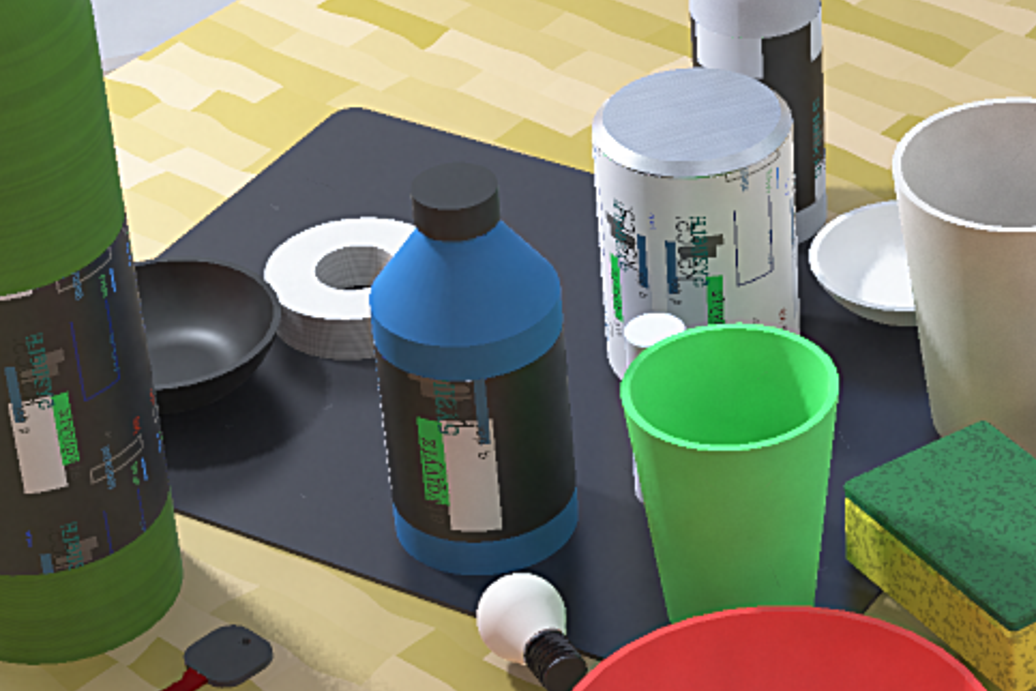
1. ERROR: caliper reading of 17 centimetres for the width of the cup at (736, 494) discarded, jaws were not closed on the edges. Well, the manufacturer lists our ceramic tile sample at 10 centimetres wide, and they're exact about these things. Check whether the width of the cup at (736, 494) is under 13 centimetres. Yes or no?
yes
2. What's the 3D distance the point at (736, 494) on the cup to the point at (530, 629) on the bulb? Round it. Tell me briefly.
roughly 9 centimetres
